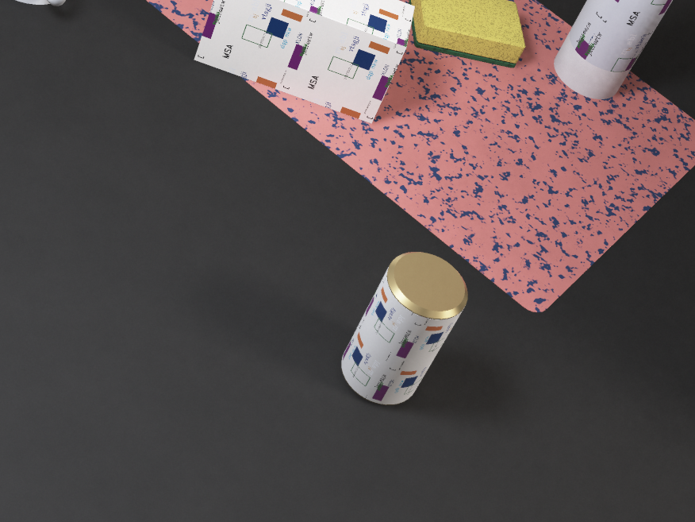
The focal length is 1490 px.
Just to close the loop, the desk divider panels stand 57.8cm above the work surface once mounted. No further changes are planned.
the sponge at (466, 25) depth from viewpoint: 152.6cm.
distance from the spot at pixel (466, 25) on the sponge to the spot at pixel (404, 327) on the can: 49.6cm.
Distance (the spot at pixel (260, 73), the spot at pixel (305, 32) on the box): 6.8cm.
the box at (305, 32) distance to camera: 136.3cm.
